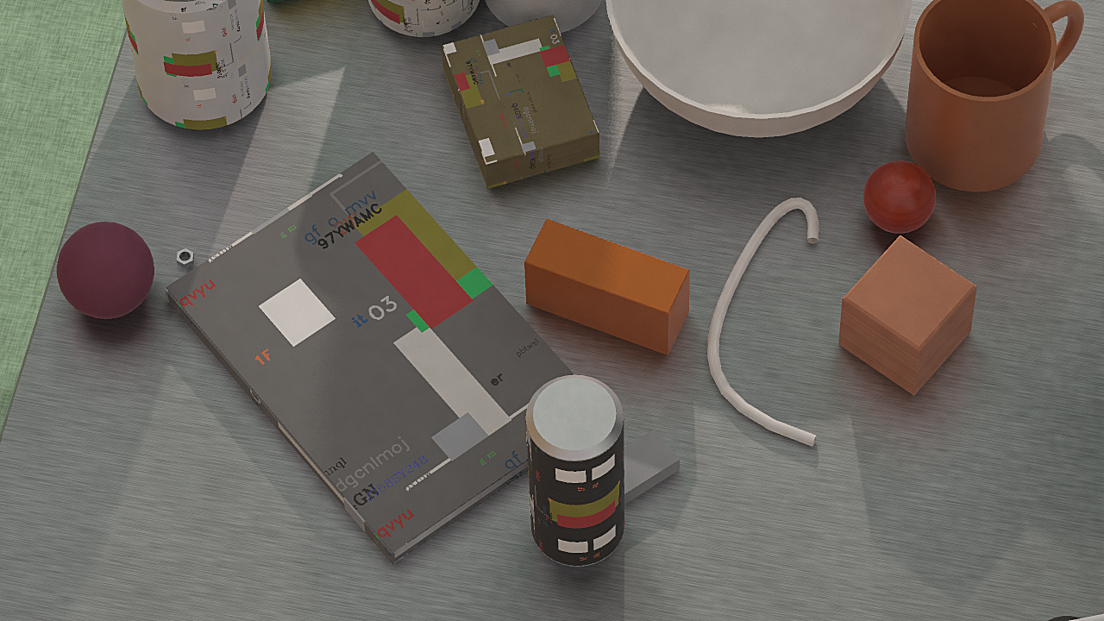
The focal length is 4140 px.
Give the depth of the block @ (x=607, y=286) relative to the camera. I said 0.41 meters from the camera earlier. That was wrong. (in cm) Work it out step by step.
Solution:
True span ≈ 9.9 cm
Edge pixels: (527, 257), (686, 315)
Span in the image = √((686 − 527)² + (315 − 257)²) = 169 px
Distance = focal length × true span ÷ span in the image = 4140 × 9.9 ÷ 169 = 242.5 cm
